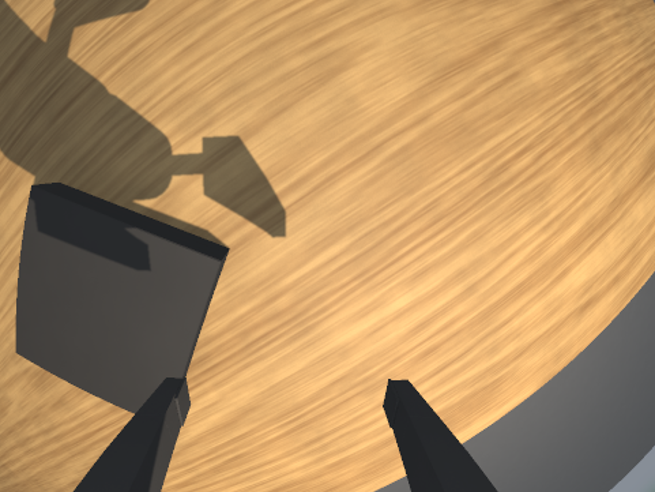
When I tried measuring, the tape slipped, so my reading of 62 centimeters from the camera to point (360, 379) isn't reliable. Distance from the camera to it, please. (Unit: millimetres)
about 278 mm

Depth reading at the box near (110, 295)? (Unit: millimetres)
about 197 mm

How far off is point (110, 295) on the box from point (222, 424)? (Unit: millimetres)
about 161 mm

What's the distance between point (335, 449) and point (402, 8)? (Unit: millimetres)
about 395 mm

